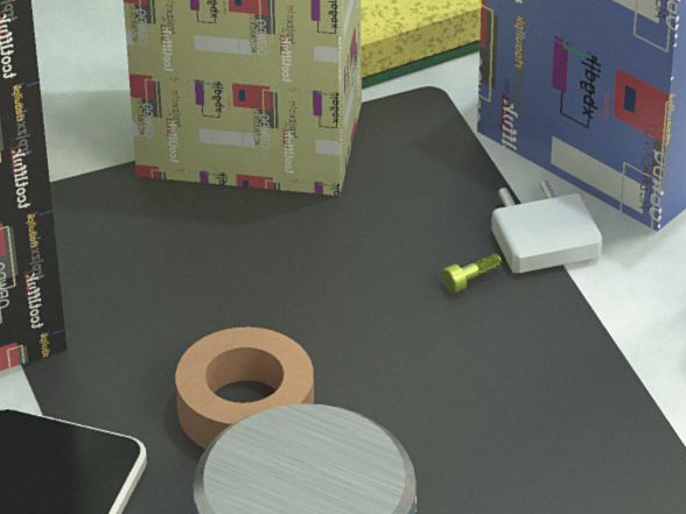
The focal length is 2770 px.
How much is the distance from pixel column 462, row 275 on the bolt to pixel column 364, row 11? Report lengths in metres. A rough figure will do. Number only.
0.17
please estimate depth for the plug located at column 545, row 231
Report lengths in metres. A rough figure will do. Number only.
1.19
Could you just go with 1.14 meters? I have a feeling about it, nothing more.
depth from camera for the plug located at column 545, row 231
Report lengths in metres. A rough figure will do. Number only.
1.19
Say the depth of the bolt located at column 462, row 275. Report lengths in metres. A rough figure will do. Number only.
1.18
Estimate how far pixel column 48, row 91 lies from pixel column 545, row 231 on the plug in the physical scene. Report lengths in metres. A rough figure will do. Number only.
0.25
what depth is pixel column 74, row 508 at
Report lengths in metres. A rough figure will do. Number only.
1.08
